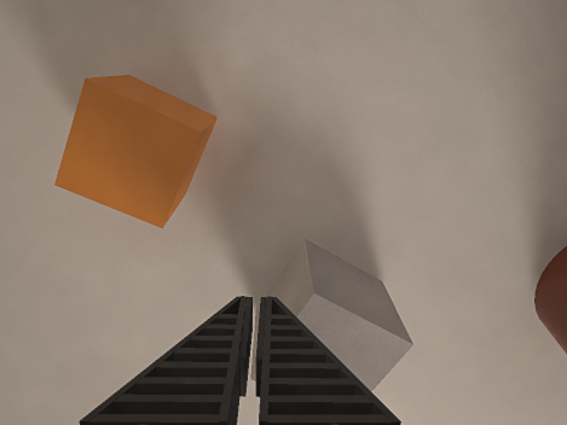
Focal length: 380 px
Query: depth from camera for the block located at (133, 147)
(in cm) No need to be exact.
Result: 11
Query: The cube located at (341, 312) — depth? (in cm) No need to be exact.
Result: 13
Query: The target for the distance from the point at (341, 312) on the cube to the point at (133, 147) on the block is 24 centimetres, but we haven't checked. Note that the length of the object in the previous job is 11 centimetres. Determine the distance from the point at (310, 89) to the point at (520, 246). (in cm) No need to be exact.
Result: 12
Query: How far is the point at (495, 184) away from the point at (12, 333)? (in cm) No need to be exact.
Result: 23
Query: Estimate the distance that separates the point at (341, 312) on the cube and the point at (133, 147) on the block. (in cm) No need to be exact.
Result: 8
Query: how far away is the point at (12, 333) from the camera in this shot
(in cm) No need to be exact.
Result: 18
